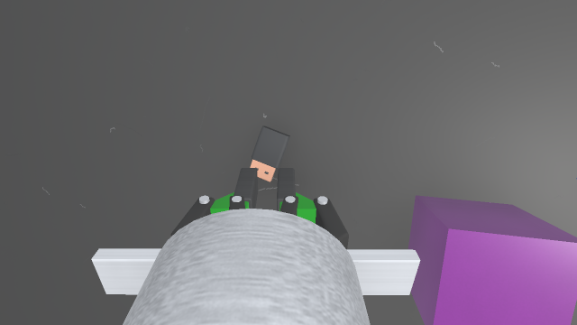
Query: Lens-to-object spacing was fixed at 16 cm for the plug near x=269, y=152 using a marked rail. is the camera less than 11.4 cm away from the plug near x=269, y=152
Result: no
